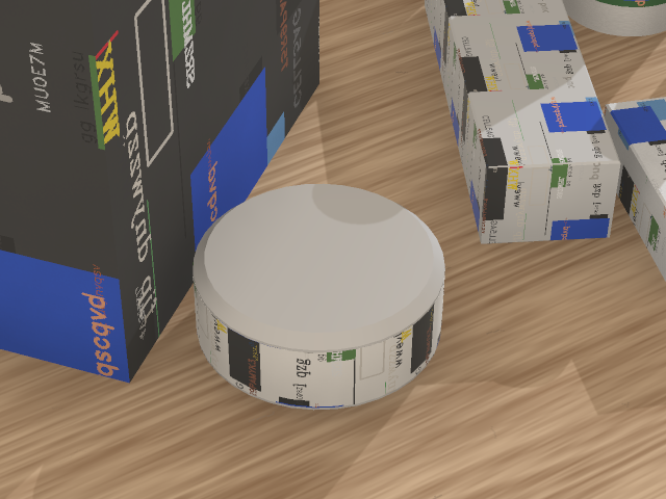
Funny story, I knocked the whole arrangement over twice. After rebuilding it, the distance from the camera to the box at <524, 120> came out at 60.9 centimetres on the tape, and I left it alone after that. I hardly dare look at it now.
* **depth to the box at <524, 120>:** 60.9 centimetres
